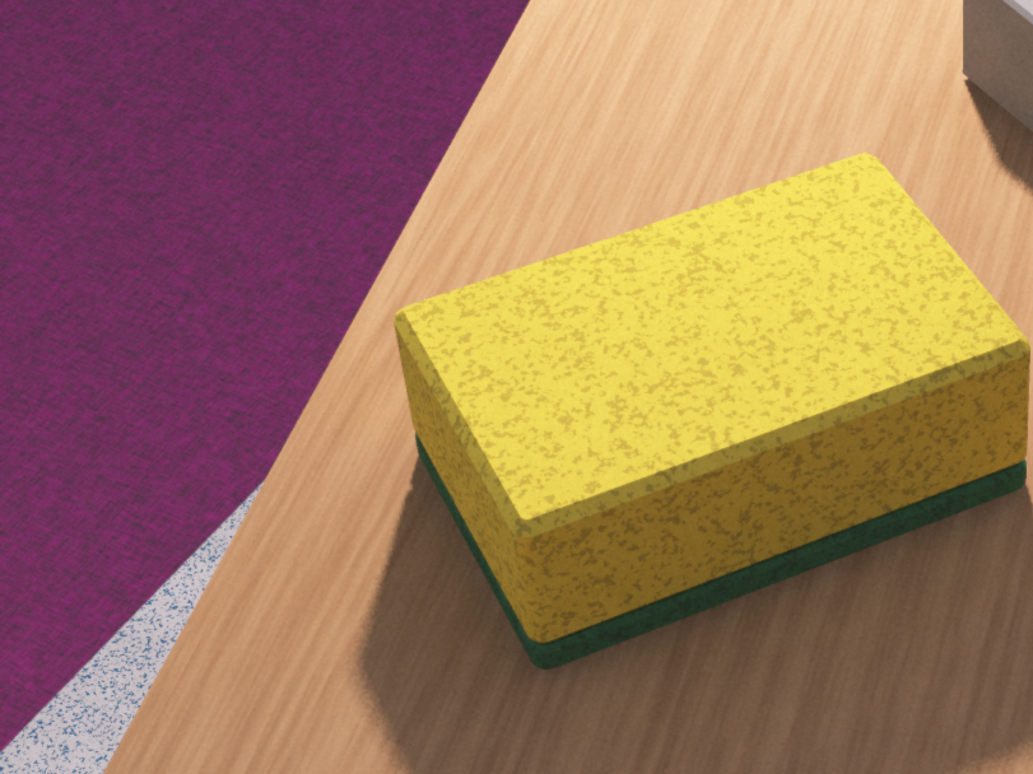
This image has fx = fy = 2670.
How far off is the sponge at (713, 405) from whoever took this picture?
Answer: About 446mm.
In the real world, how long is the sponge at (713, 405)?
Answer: About 103mm.
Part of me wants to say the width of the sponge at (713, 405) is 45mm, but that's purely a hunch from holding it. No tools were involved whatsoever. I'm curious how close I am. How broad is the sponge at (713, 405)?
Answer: About 69mm.
